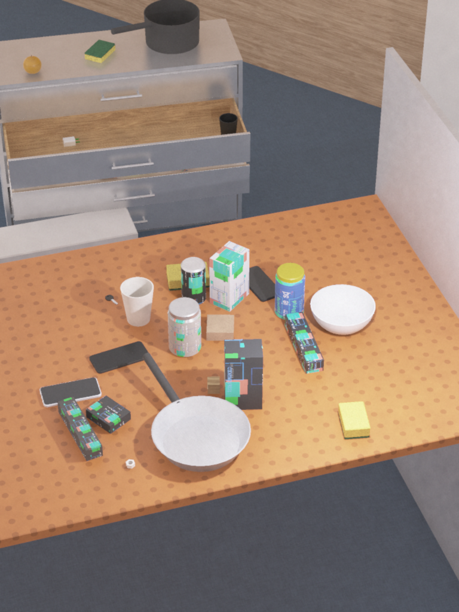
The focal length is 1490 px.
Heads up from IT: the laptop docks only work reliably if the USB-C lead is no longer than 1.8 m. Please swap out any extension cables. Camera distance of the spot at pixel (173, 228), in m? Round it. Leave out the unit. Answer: 5.7
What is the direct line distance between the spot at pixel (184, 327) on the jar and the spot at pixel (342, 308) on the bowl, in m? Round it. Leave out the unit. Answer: 0.5
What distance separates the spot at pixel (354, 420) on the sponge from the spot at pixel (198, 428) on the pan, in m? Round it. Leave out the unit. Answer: 0.4
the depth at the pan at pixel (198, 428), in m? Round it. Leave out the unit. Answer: 3.7
